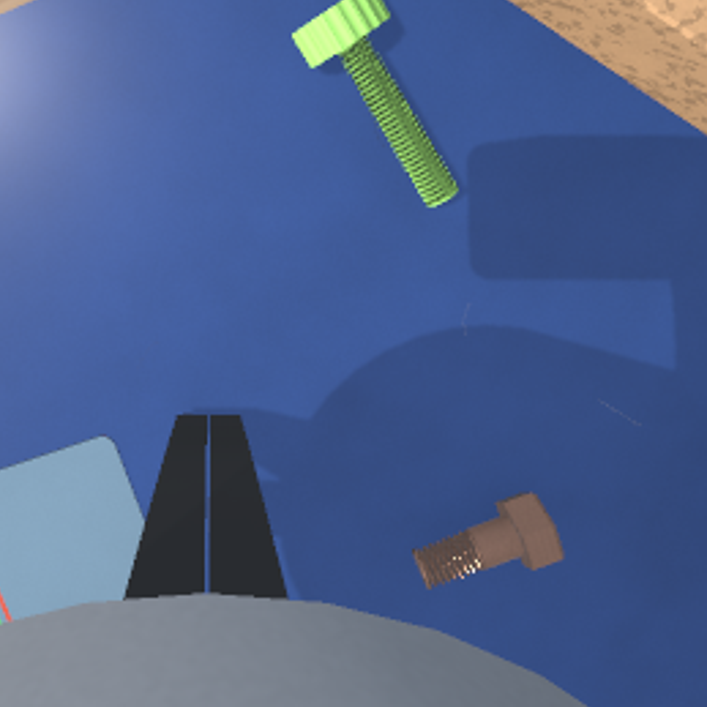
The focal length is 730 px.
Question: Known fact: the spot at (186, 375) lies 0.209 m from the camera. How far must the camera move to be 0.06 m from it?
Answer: That comes to 0.149 m.

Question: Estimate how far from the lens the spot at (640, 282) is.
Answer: The camera is 0.23 m from the spot at (640, 282).

